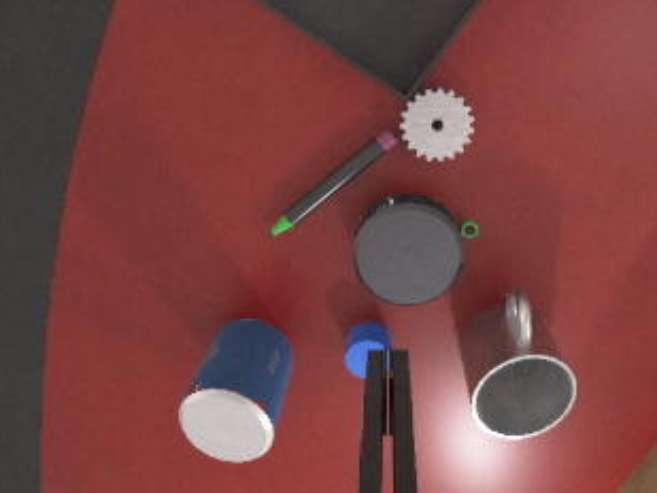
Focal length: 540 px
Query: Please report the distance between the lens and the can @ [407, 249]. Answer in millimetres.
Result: 400mm.
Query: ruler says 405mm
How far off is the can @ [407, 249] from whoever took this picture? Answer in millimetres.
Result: You said it's 405mm.
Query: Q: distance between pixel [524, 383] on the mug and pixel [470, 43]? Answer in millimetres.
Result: Straight line: 303mm.
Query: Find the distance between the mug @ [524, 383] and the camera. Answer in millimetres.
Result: It's 468mm away.
